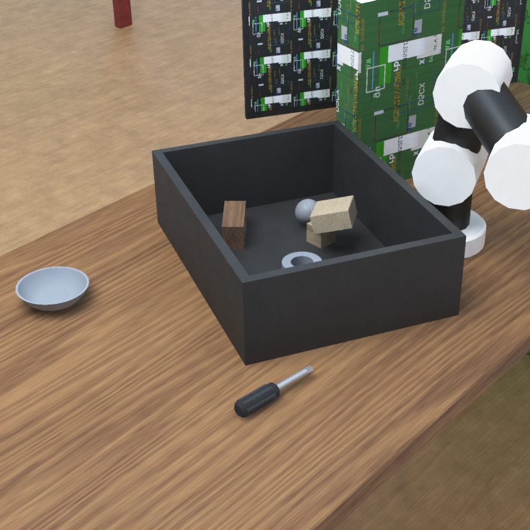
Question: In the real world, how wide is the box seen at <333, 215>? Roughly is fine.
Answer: 7 cm

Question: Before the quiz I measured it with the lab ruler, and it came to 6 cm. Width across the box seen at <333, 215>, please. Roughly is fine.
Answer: 6 cm

